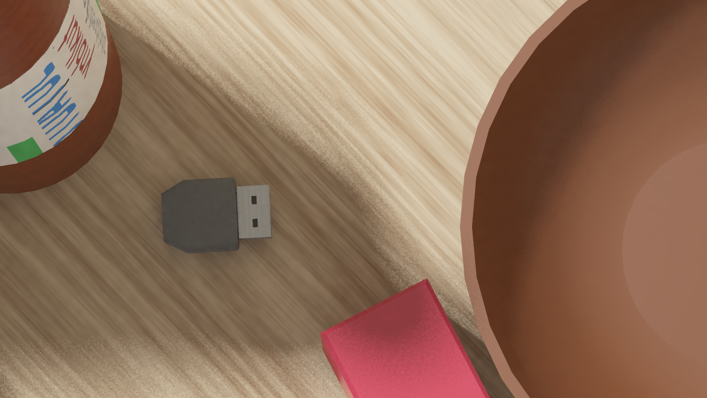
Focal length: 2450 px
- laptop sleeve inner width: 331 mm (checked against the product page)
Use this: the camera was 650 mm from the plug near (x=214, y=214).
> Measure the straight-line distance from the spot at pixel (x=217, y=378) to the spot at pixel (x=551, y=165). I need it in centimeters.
The vector from the spot at pixel (x=217, y=378) to the spot at pixel (x=551, y=165) has a length of 10.5 centimeters.
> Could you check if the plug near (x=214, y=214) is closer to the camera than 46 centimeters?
nope
